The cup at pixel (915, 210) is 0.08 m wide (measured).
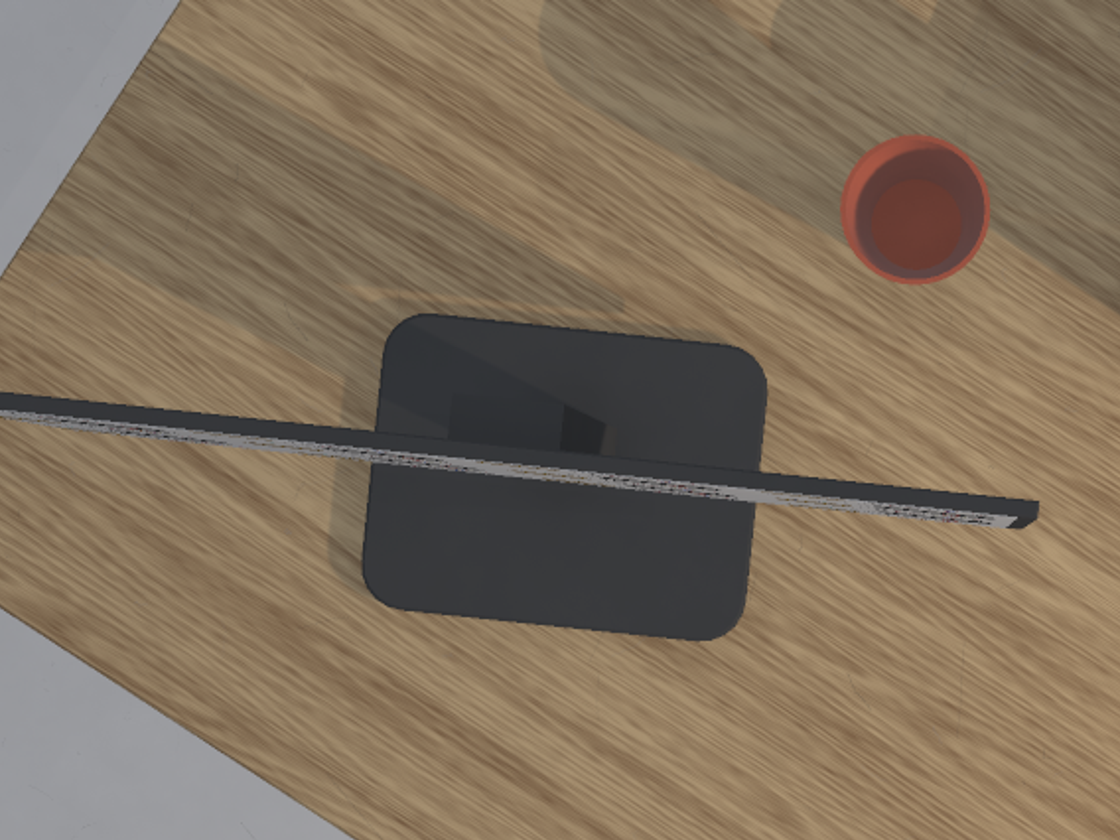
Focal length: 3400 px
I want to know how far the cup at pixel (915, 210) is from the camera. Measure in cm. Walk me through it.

Real size ≈ 8.0 cm (your figure)
Edges: (862, 156), (967, 261)
Size in pixels = √((967 - 862)² + (261 - 156)²) = 148 px
Depth = focal length × real size / size in pixels = 3400 × 8.0 / 148 = 183.8 cm
